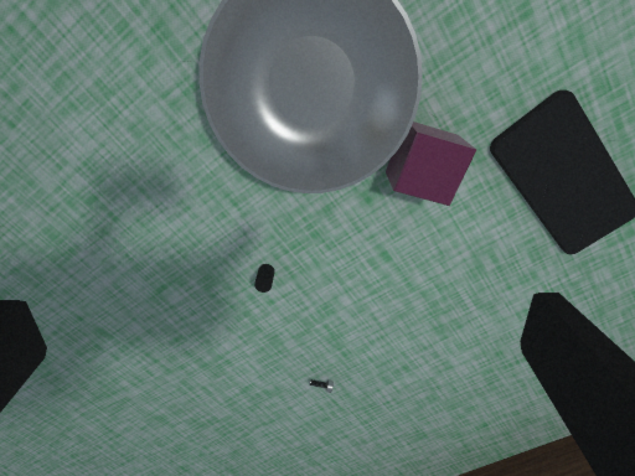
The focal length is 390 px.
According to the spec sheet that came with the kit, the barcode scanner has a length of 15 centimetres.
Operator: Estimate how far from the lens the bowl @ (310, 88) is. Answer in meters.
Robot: 0.33 metres
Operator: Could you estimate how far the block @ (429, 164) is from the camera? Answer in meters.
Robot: 0.313 metres
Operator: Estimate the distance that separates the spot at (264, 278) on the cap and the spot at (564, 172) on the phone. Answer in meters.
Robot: 0.302 metres
